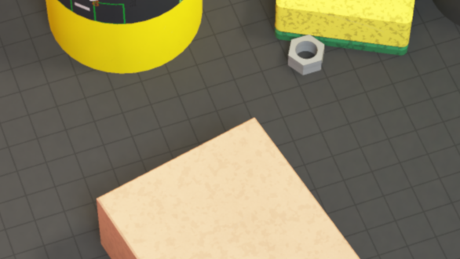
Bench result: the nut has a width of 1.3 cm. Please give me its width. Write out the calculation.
True span ≈ 1.3 cm (given)
Answer: 1.3 cm
